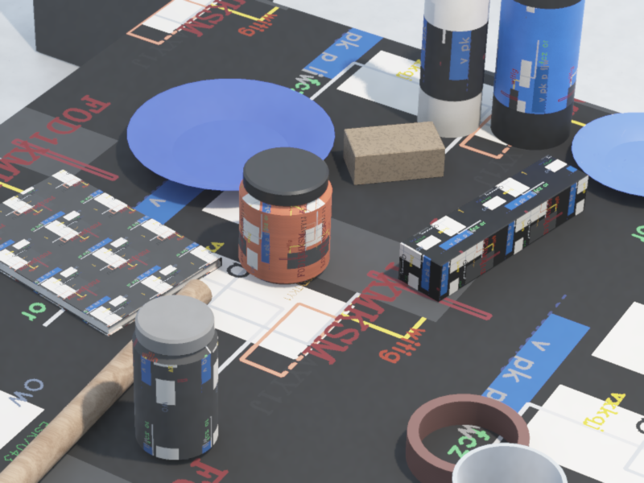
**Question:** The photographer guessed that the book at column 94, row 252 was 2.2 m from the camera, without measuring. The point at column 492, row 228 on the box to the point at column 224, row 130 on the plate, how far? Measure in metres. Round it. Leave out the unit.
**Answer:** 0.3

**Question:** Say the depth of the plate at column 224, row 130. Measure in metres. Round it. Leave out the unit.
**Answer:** 2

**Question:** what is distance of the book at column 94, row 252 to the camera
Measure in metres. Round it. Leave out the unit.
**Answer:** 1.8

